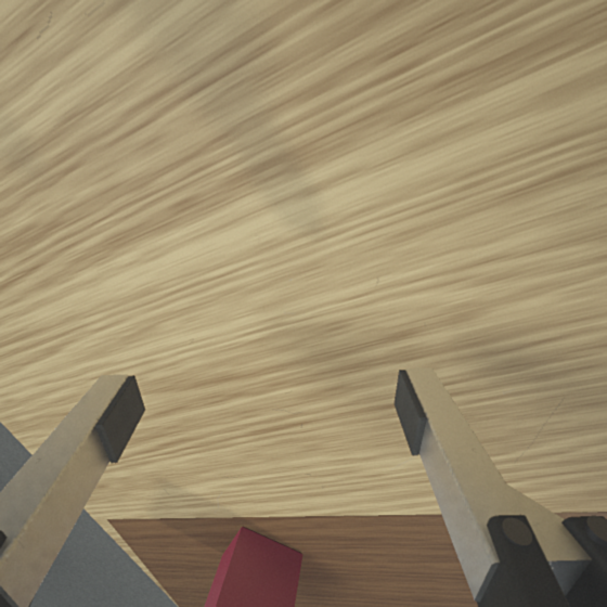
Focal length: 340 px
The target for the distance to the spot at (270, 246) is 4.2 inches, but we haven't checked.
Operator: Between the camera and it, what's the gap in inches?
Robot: roughly 5.4 inches
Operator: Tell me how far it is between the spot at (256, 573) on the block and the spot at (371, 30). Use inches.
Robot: roughly 11.1 inches
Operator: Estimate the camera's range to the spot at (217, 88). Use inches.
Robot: roughly 4.5 inches
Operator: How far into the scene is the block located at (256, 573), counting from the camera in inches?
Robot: roughly 8.3 inches
